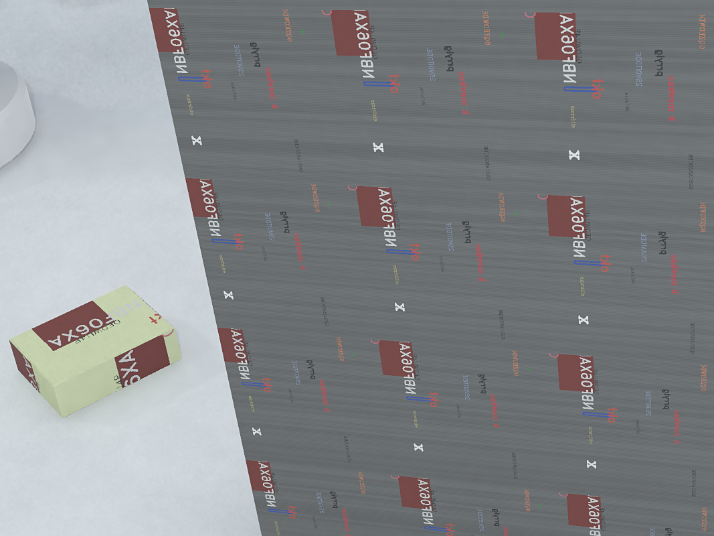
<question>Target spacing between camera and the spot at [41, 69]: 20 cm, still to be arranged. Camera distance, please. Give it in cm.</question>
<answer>113.9</answer>
